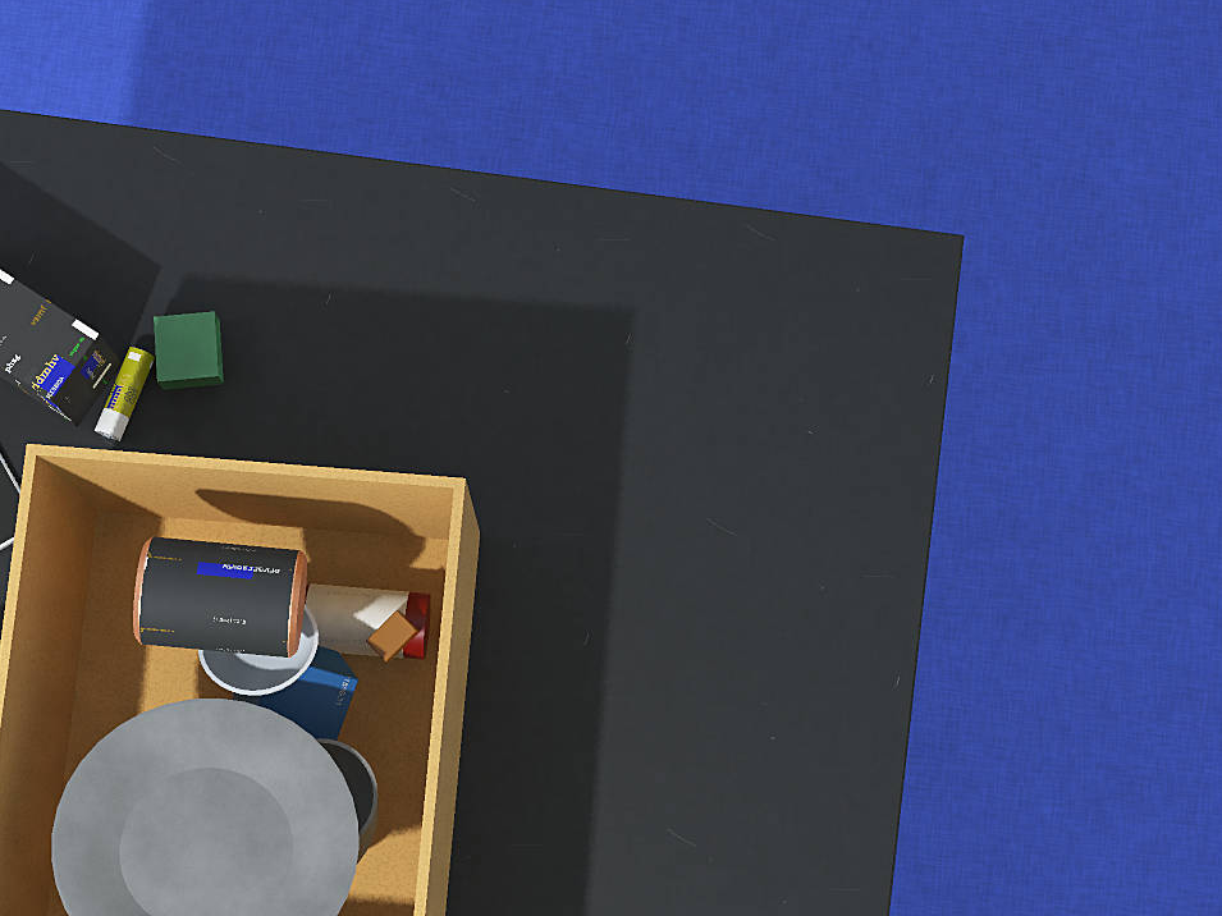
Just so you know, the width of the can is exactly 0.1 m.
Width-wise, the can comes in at 0.1 m.
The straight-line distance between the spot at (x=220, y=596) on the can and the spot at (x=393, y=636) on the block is 0.25 m.
